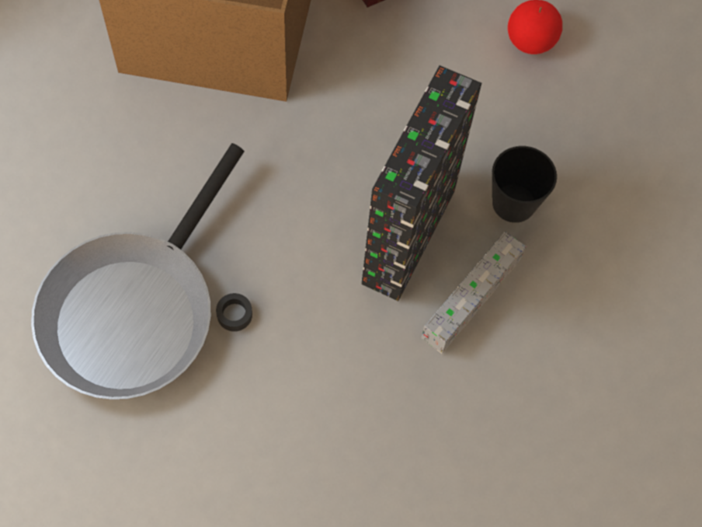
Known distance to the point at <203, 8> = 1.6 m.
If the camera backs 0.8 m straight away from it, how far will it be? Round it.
That would be 2.4 m.
